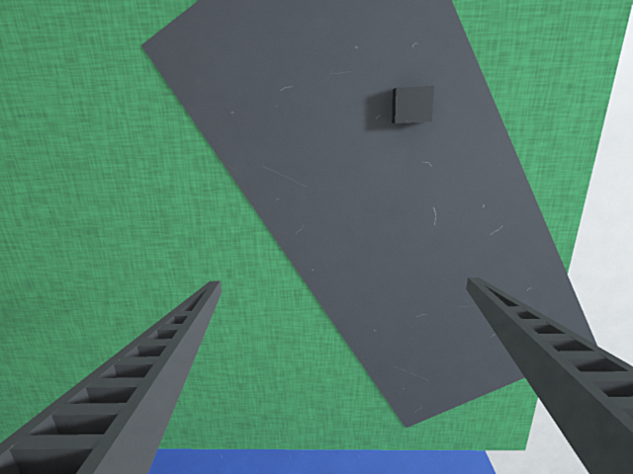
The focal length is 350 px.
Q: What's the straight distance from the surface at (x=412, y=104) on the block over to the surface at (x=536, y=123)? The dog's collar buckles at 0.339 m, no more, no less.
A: around 0.111 m
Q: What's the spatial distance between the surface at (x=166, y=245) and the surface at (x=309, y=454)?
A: around 0.417 m
